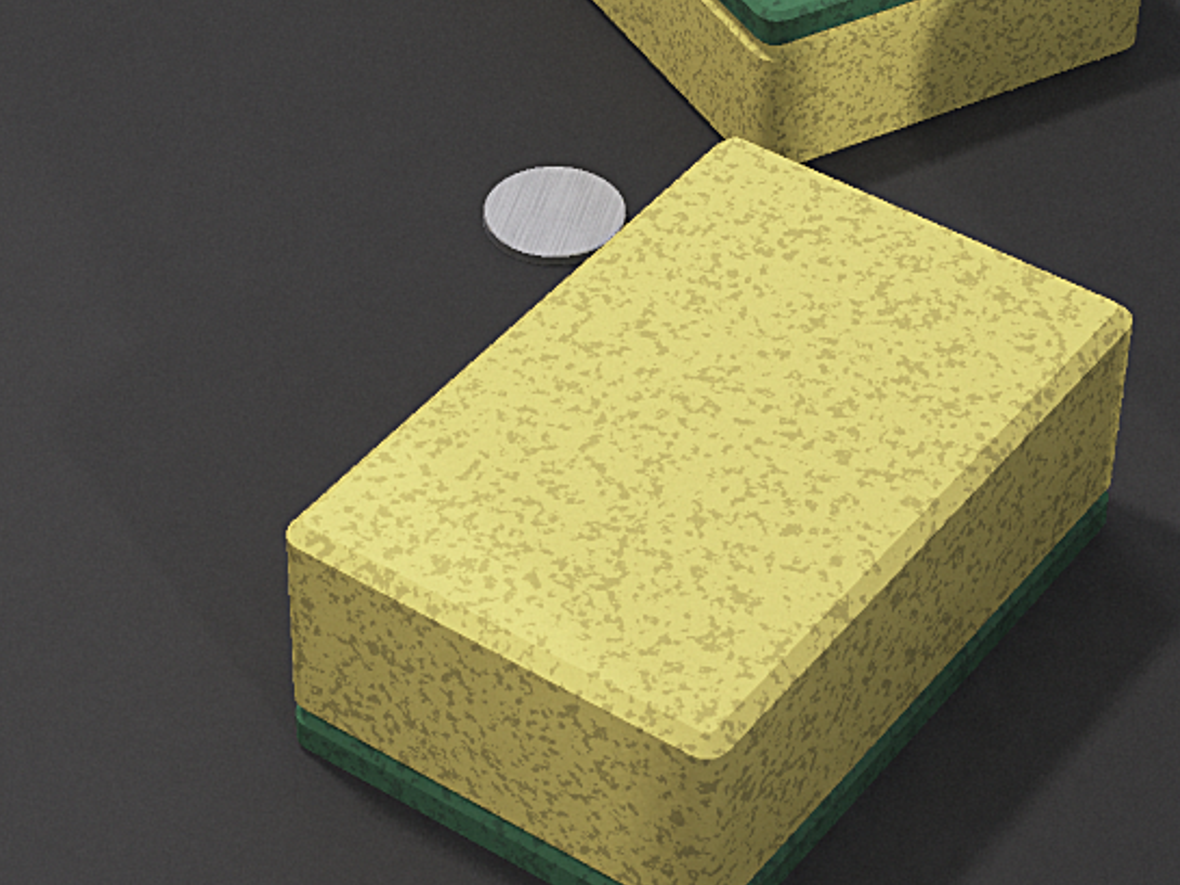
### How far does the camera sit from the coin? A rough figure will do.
0.56m

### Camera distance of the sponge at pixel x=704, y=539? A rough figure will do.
0.46m

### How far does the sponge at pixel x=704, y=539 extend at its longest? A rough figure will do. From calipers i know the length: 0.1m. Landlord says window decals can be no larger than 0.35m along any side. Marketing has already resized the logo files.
0.1m

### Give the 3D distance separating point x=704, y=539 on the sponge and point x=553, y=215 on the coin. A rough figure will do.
0.11m

